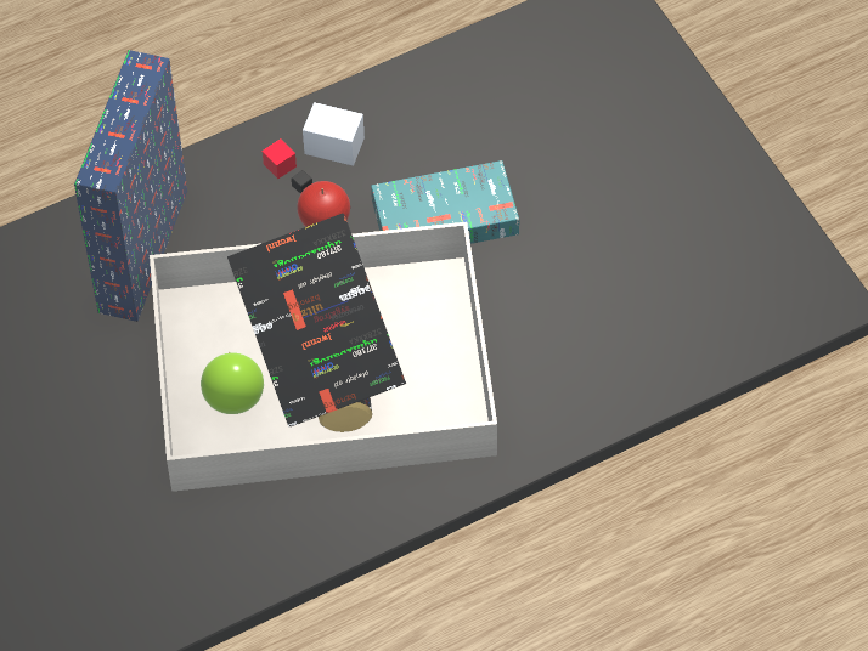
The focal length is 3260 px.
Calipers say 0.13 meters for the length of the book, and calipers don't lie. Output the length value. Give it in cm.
13 cm
